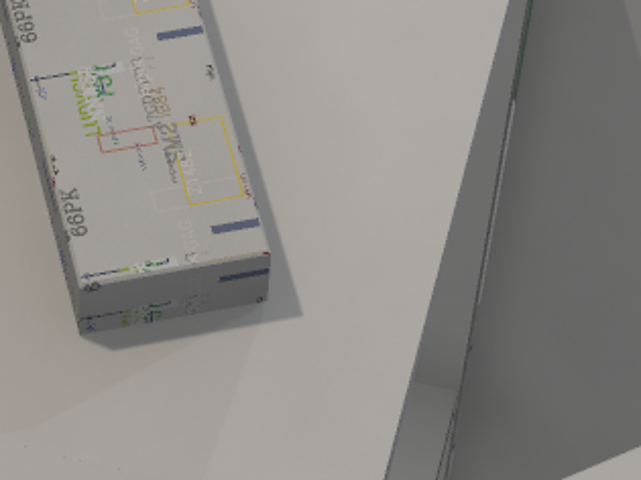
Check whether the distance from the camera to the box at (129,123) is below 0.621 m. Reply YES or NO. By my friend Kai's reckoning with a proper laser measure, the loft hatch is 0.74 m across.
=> NO
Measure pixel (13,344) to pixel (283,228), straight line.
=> Around 0.074 m
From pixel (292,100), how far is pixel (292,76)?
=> Around 0.008 m
